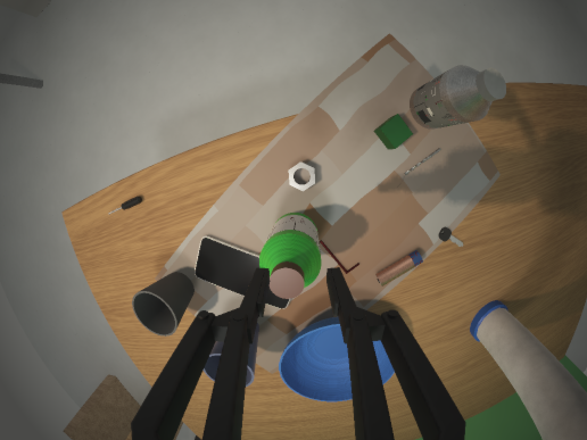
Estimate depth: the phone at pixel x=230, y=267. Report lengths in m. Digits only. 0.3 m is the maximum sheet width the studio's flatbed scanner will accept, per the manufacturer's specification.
0.347
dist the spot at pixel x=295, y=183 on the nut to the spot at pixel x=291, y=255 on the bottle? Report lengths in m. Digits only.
0.114
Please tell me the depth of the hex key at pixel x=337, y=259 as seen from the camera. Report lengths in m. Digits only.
0.34
